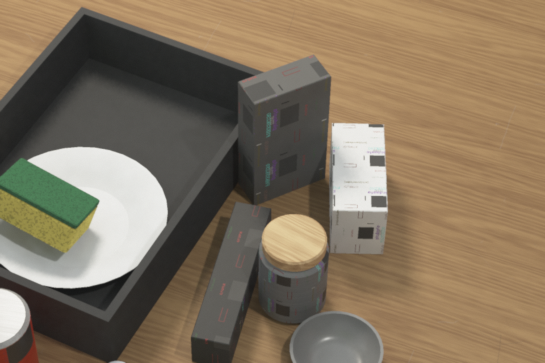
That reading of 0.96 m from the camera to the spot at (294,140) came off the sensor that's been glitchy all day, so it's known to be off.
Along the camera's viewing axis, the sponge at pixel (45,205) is 1.55 m out.
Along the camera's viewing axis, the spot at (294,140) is 1.6 m out.
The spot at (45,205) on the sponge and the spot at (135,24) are 0.37 m apart.
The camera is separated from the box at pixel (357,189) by 1.57 m.
